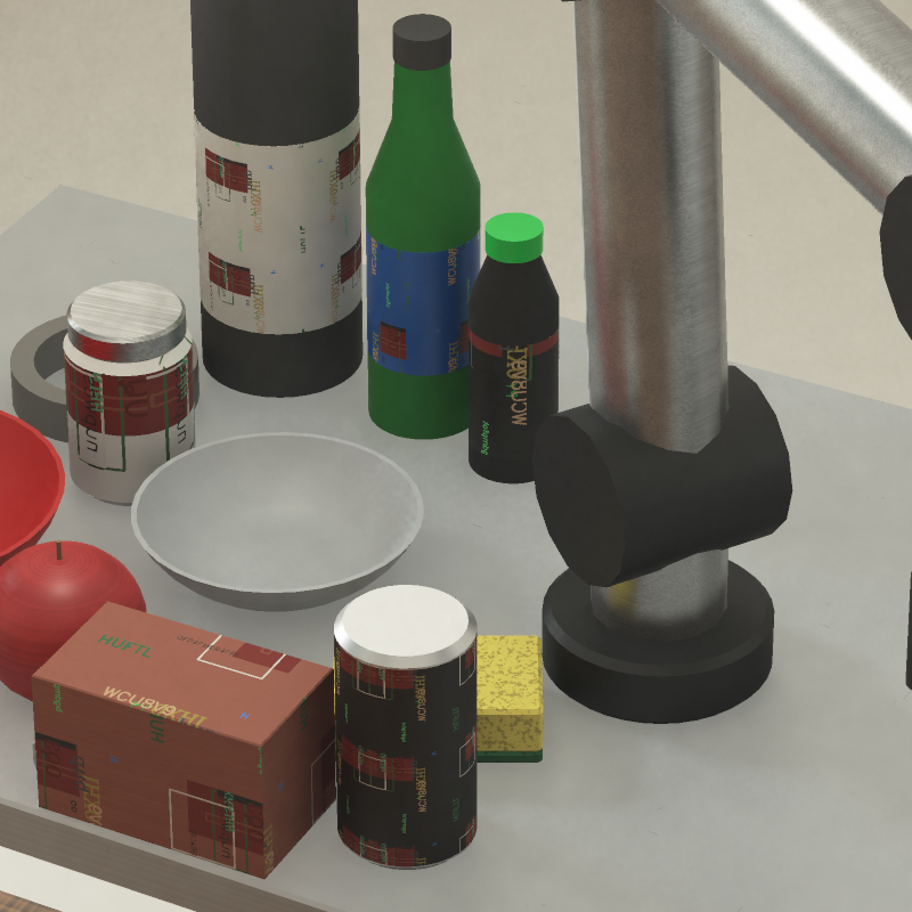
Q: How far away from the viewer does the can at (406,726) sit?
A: Close to 2.27 m.
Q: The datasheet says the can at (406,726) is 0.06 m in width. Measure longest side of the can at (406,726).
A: It's 0.12 m long.
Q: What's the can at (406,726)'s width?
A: 0.06 m
